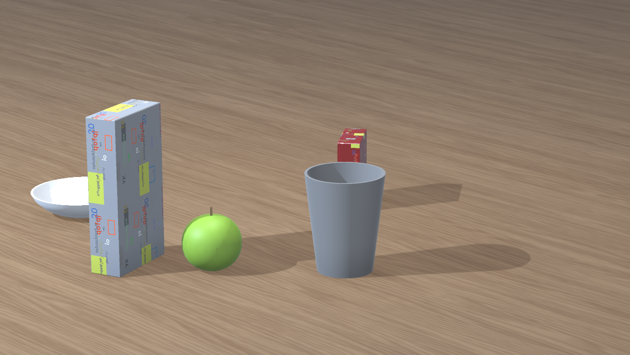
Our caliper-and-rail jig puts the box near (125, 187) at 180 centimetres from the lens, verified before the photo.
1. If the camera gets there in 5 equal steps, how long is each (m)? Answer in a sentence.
That would be 0.36 metres.
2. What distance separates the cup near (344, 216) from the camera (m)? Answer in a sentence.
That's 1.78 metres.
